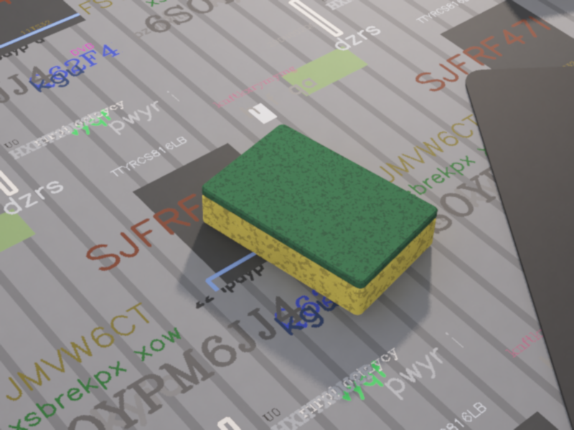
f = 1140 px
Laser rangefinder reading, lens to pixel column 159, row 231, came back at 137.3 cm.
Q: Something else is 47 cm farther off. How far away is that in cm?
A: 184.3
